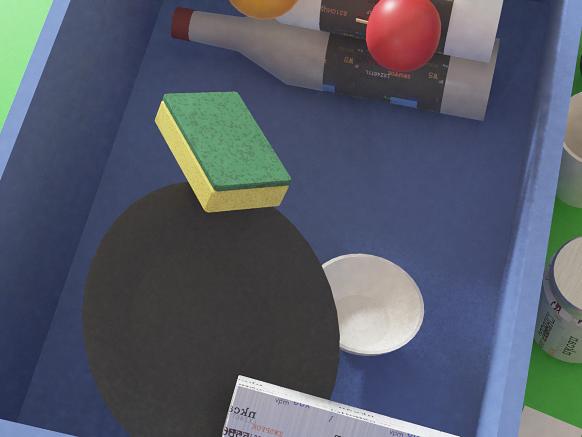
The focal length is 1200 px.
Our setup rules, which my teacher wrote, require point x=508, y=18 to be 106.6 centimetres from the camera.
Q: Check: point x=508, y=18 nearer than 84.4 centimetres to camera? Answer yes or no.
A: no
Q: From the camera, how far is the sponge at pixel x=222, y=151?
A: 89.7 centimetres
